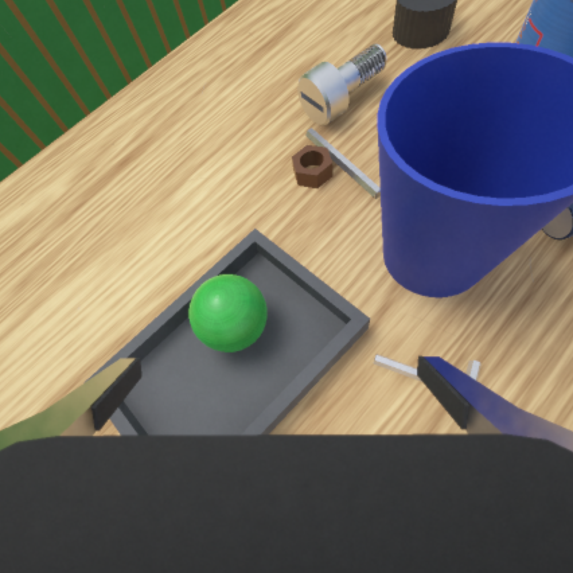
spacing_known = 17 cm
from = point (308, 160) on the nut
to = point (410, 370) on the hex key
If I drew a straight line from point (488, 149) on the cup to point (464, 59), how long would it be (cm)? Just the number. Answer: 5
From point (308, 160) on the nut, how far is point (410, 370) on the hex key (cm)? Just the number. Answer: 17
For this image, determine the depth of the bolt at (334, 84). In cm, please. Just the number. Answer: 27.5
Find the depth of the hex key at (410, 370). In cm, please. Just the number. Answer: 20.6
